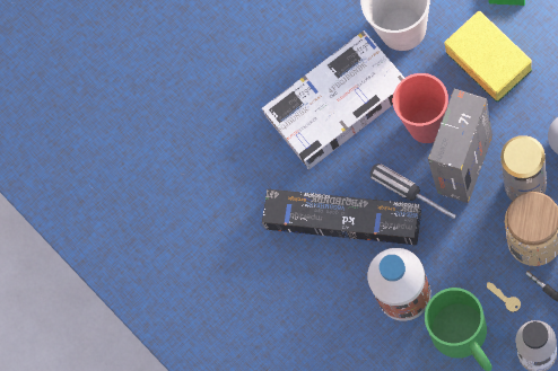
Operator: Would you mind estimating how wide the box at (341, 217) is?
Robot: The box at (341, 217) measures 5 centimetres across.
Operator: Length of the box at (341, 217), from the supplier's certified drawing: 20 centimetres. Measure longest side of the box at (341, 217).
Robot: The overall length of the box at (341, 217) works out to 20 centimetres.
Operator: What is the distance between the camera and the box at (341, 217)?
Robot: Seen from the camera, the box at (341, 217) lies at a depth of 218 centimetres.
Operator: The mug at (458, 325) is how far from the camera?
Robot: The mug at (458, 325) is at a depth of 217 centimetres.
